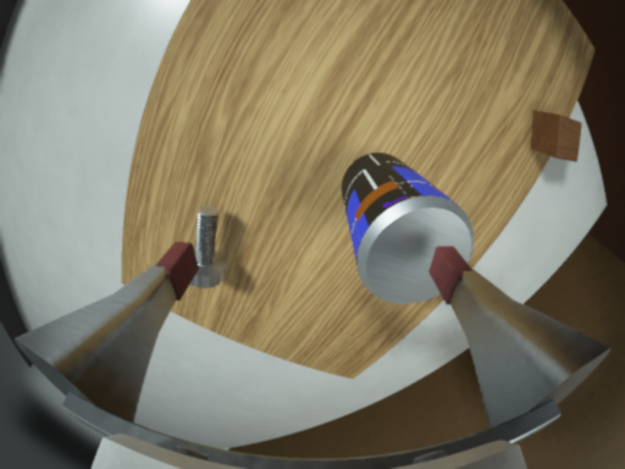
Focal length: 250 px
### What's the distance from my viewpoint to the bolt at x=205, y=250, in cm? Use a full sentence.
The distance between the lens and the bolt at x=205, y=250 is 22.7 cm.

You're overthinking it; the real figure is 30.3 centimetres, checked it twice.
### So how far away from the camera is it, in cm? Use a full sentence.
The depth of the bolt at x=205, y=250 is 30.3 cm.

